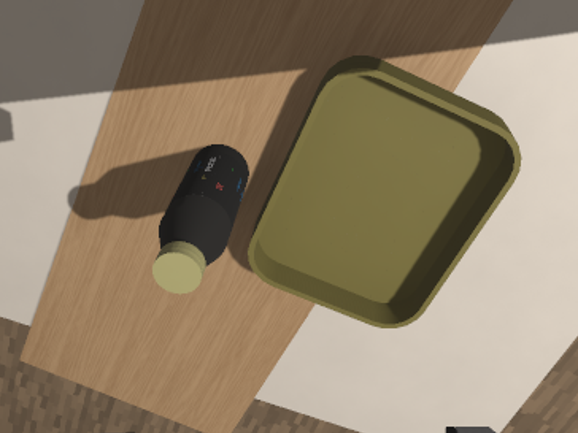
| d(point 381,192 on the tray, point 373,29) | 12.6 centimeters |
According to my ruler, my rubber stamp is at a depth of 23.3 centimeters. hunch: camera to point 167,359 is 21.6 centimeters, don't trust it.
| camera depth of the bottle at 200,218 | 40.6 centimeters |
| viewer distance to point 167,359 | 61.5 centimeters |
